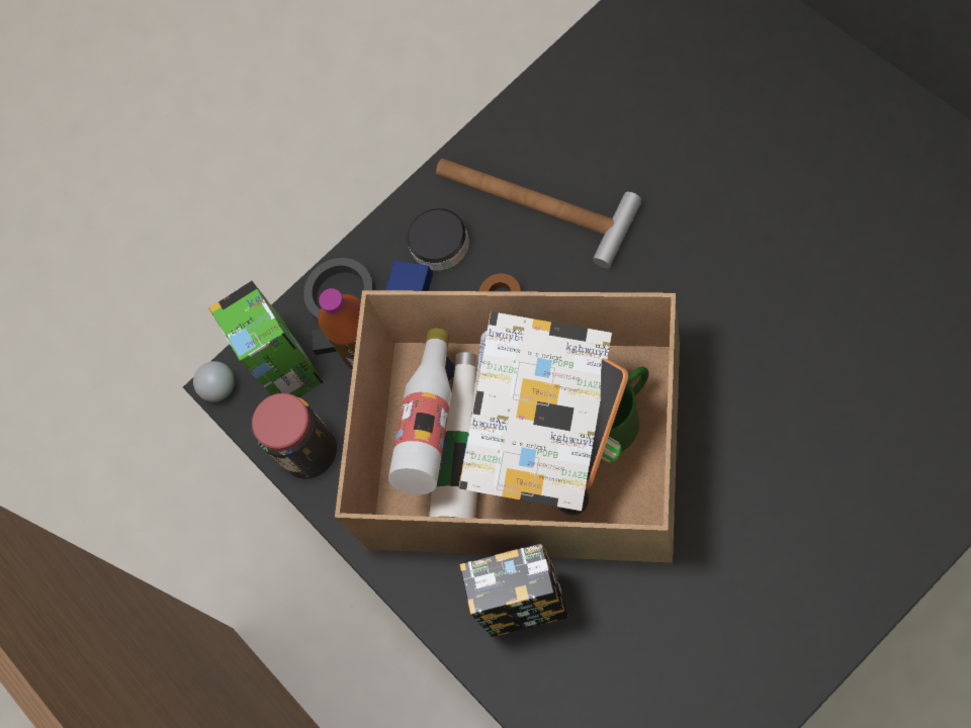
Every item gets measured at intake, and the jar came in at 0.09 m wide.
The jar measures 0.09 m across.
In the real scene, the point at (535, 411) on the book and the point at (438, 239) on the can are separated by 0.42 m, point to point.
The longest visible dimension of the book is 0.25 m.
